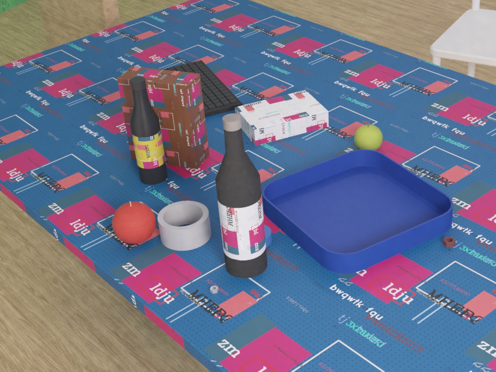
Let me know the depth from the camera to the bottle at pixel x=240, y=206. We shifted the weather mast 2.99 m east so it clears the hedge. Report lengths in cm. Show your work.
True size ≈ 7.4 cm
Edges: (217, 198), (261, 193)
Size in the image = sqrt((261 - 217)^2 + (198 - 193)^2) = 44 px
Focal length ≈ 840 px
Distance = focal length * true size / size in the image = 840 * 7.4 / 44 = 141.3 cm
